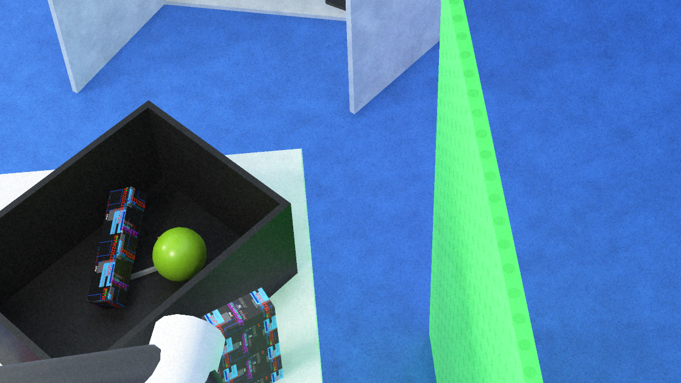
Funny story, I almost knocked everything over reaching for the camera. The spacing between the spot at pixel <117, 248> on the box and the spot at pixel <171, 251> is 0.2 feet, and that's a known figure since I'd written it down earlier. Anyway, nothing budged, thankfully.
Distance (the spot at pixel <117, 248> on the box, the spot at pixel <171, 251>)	0.2 feet.
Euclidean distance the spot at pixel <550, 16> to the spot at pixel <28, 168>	3 feet.
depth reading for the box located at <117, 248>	4.6 feet.
